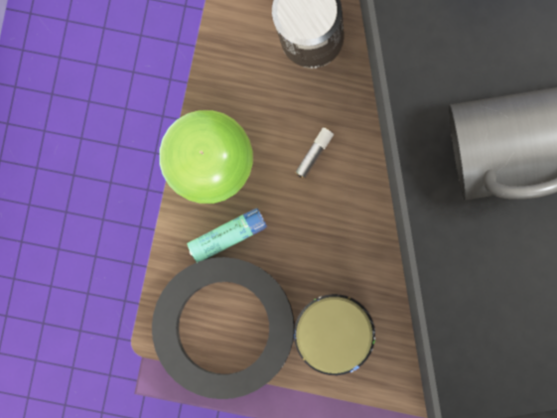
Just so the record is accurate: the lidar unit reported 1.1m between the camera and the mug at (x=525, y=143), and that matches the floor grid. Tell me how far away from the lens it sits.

1.1m

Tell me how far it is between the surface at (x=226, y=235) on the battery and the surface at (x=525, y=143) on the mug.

approx. 0.2m

